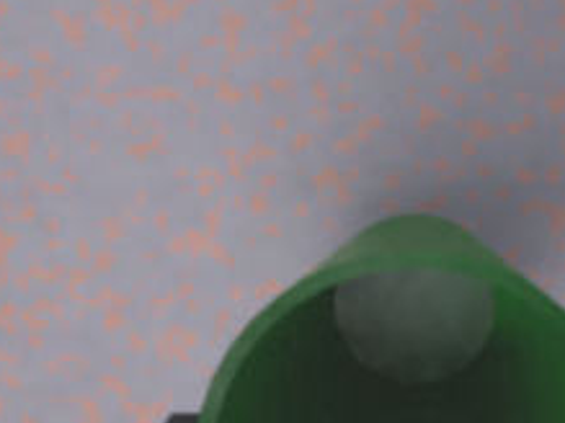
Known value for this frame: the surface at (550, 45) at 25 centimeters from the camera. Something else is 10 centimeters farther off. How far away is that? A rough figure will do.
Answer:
35 centimeters
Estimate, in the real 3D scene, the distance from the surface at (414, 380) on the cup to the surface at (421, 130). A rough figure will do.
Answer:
8 centimeters
